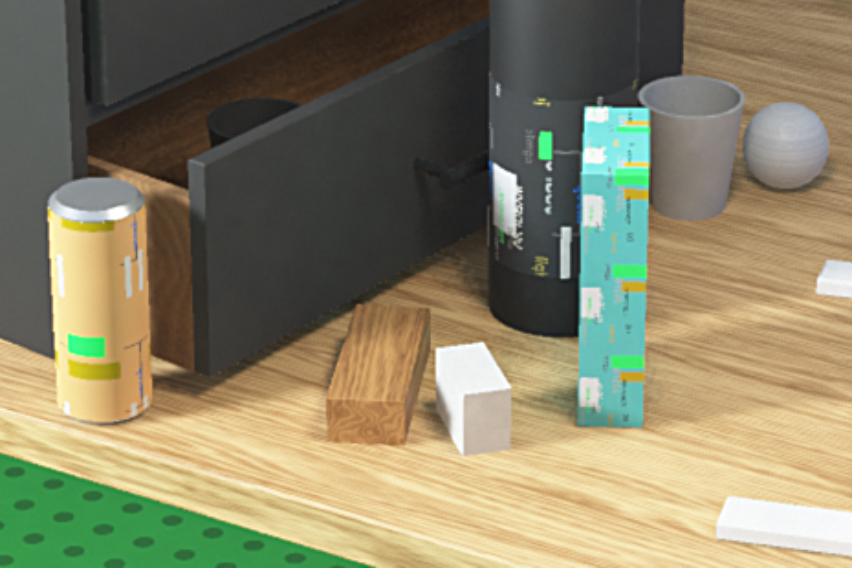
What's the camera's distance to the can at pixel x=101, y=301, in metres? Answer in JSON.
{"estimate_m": 1.95}
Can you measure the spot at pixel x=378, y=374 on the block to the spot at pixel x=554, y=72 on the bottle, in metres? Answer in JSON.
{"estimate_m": 0.2}
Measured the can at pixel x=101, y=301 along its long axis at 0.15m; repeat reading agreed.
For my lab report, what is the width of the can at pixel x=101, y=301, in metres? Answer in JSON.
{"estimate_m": 0.06}
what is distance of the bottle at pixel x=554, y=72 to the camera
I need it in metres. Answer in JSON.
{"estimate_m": 2.18}
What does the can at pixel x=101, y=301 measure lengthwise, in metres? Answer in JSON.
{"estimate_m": 0.15}
